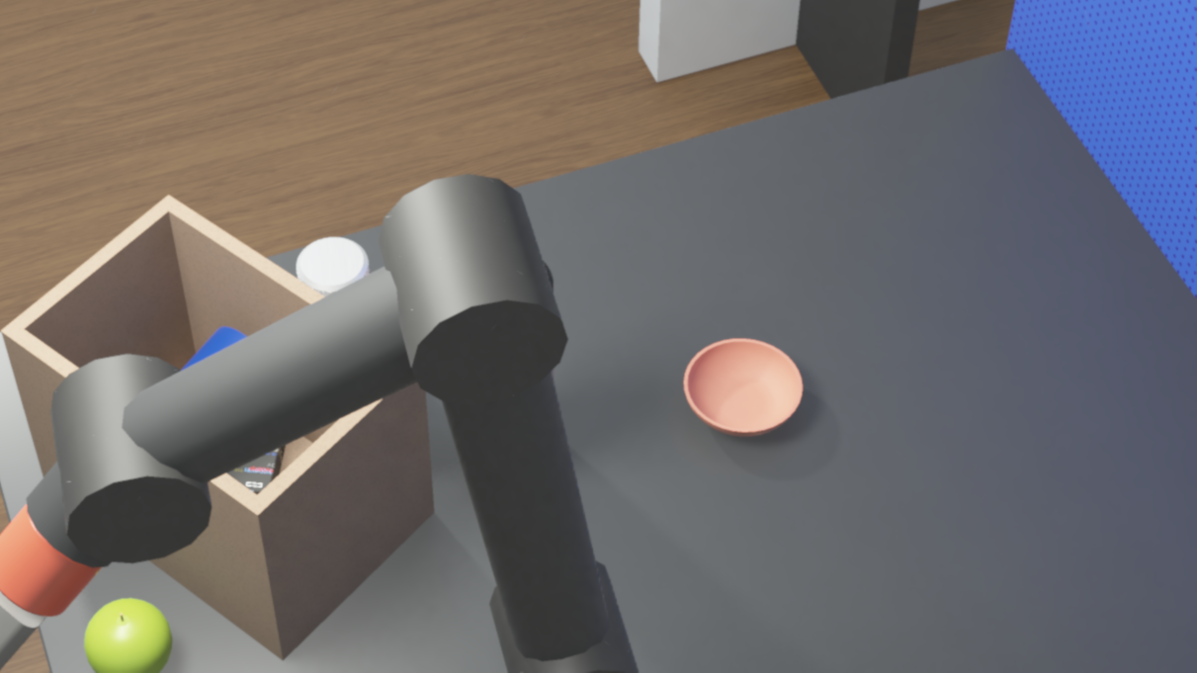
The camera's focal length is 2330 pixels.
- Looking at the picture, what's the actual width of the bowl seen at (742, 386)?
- 0.11 metres
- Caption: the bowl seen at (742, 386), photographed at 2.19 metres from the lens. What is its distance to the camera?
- 2.19 metres
